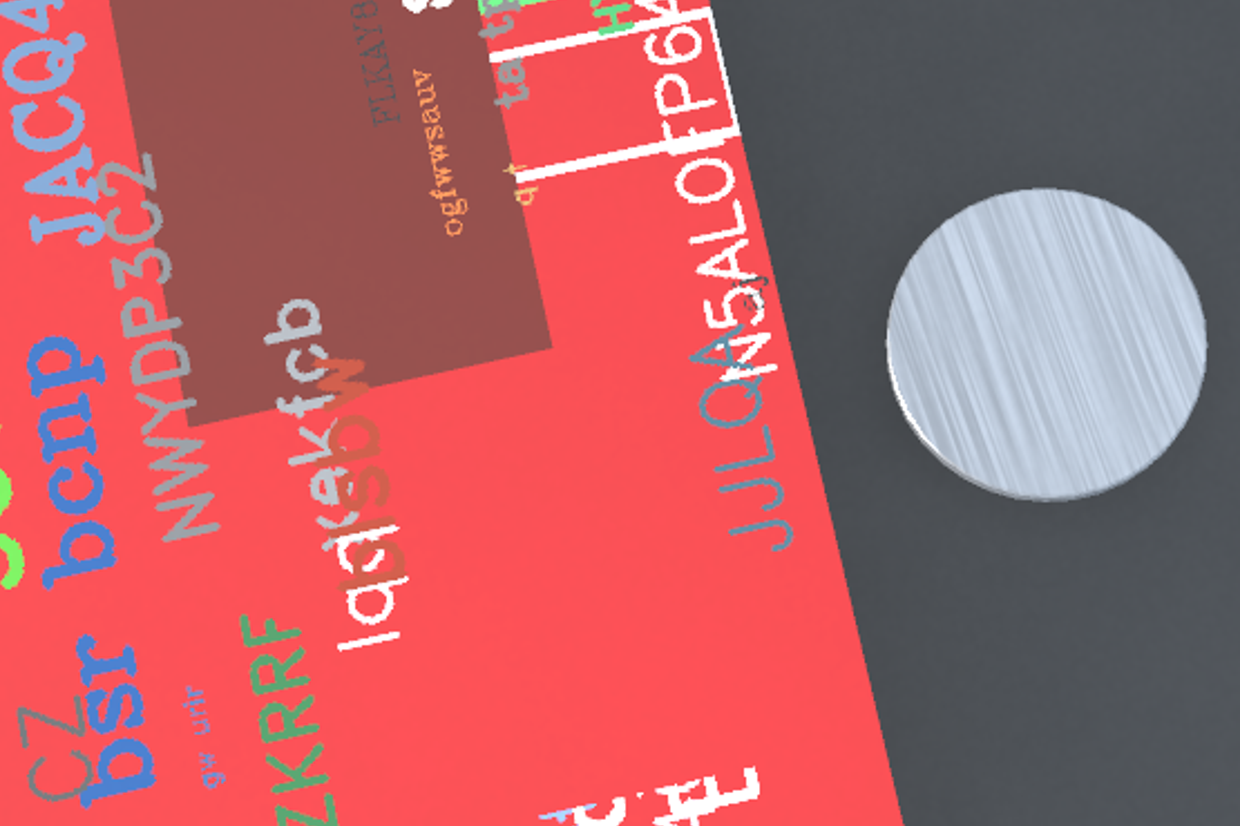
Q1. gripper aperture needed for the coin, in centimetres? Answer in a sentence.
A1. Measured across, the coin comes to 2.5 cm.

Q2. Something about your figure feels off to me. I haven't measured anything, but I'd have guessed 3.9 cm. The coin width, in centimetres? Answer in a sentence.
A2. Width-wise, the coin comes in at 2.5 cm.

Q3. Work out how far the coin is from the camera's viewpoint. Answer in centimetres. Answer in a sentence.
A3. Seen from the camera, the coin lies at a depth of 22.9 cm.

